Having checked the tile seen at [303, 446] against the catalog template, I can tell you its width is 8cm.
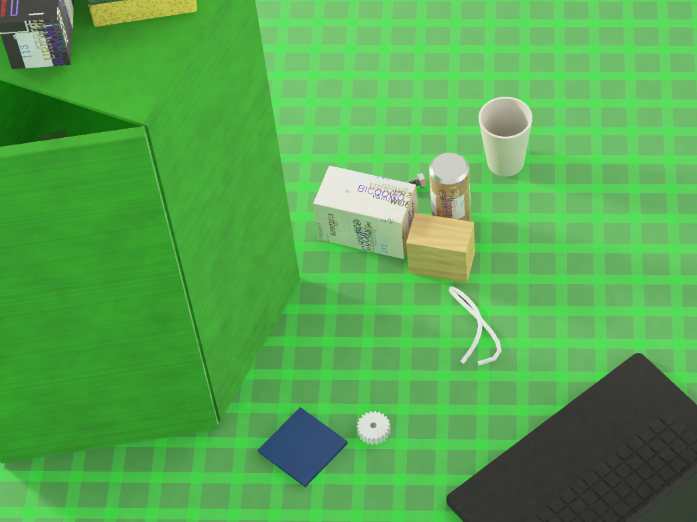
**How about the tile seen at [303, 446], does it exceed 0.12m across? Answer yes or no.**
No.

